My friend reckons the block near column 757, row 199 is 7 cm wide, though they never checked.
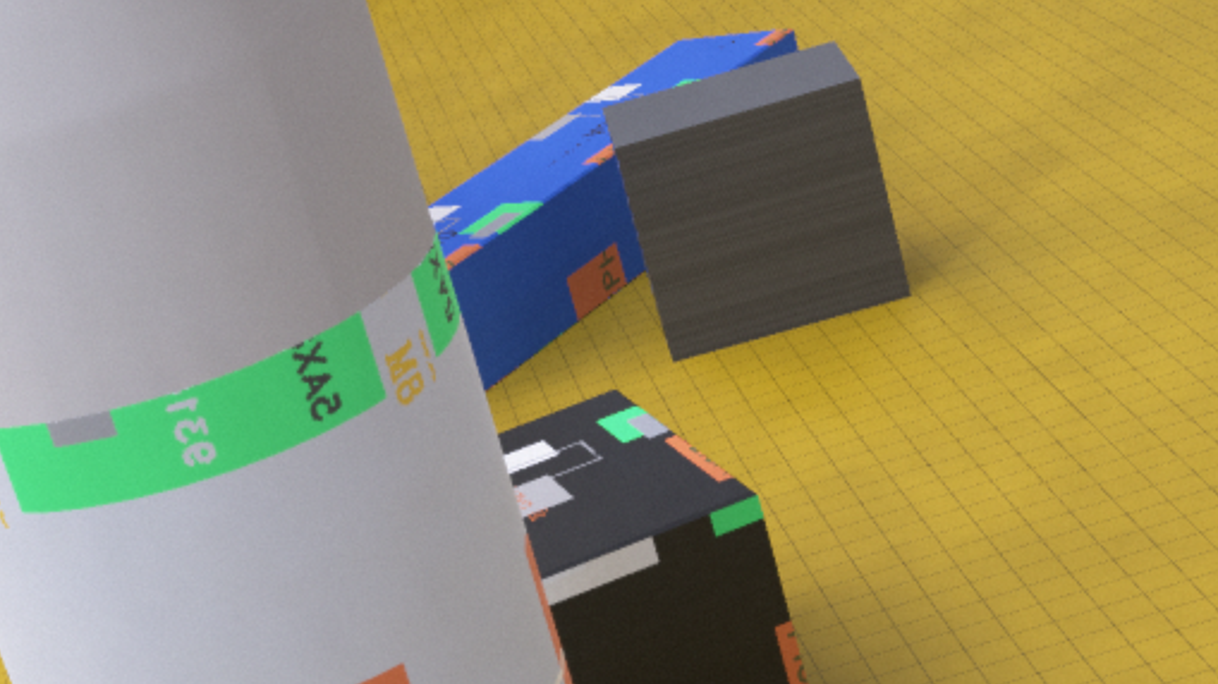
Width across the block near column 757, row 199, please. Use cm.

6.5

